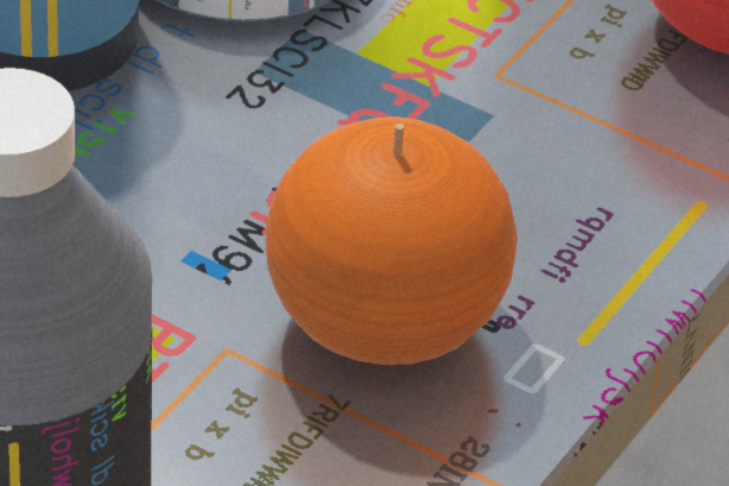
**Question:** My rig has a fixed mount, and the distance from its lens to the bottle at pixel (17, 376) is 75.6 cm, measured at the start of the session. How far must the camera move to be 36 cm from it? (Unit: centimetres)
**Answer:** 39.6 cm

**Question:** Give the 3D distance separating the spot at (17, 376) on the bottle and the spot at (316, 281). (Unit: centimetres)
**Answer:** 15.7 cm

